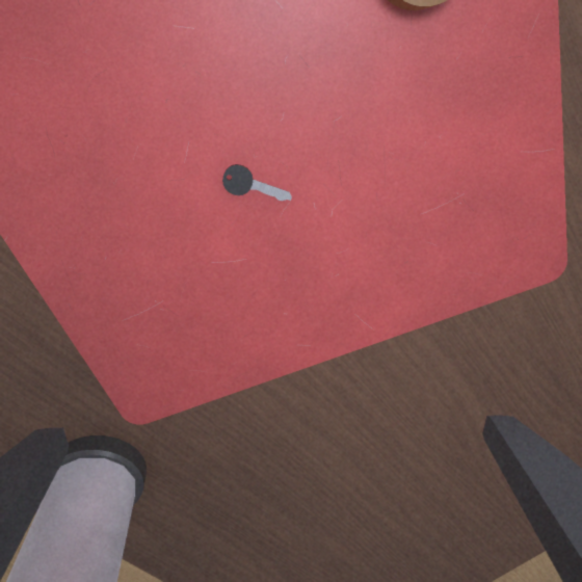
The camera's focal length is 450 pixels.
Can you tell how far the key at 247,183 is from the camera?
33.6 centimeters
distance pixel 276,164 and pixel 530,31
20.4 centimeters
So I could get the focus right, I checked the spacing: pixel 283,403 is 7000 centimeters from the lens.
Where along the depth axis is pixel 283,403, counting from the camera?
I think there's been a mix-up: it looks like 43.7 centimeters, not 7000 centimeters.
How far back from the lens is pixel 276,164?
33.7 centimeters
